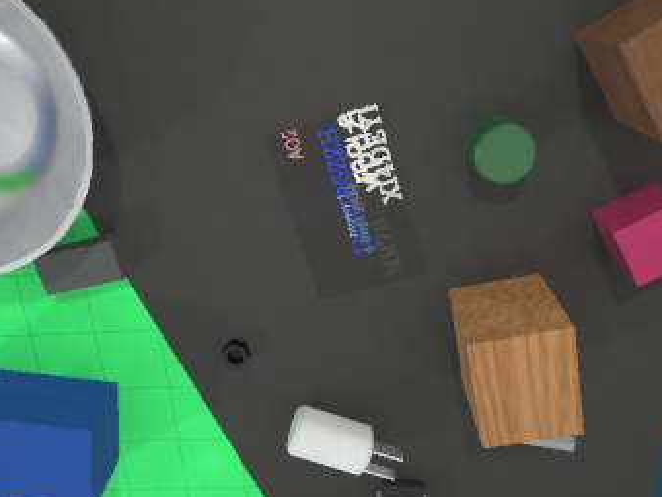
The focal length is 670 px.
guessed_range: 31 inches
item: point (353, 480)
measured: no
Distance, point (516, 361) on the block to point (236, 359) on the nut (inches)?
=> 5.6
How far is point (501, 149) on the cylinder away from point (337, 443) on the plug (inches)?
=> 6.5
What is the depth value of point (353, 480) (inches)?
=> 15
